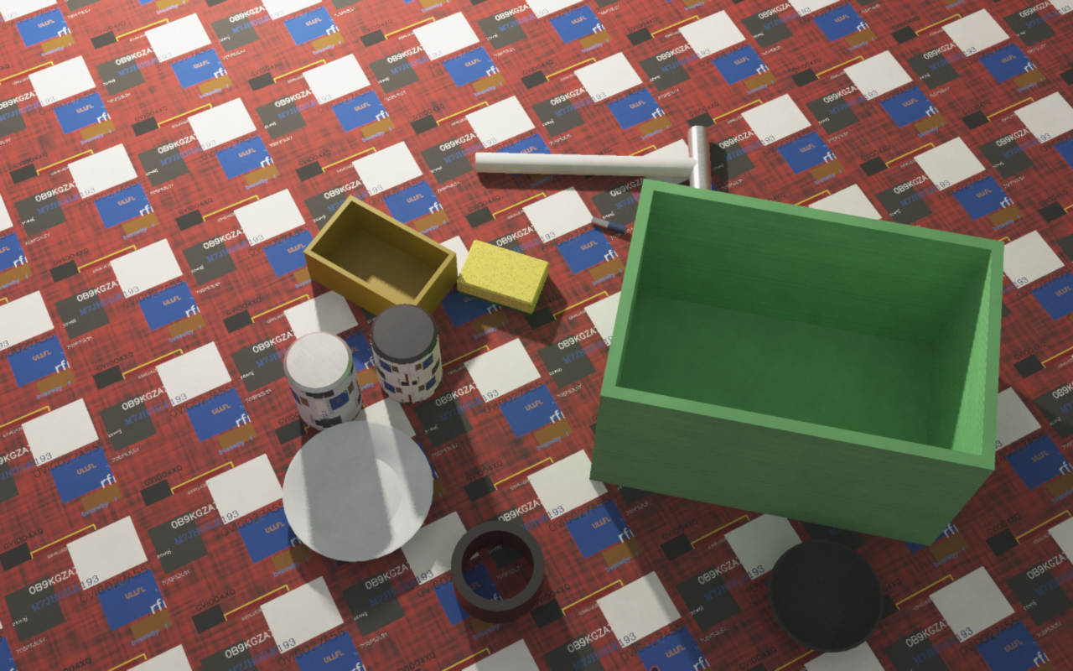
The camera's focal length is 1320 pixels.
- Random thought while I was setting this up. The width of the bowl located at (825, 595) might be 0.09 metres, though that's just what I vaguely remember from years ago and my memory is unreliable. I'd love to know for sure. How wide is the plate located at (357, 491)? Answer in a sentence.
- It measures about 0.16 metres.
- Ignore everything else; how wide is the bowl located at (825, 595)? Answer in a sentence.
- My estimate is 0.12 metres.
